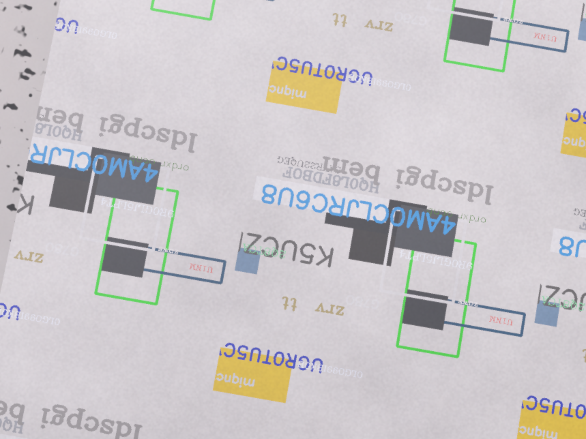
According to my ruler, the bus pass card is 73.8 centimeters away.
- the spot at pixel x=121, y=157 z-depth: 68.2 centimeters
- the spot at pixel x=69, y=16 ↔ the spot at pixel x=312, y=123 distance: 6.5 centimeters
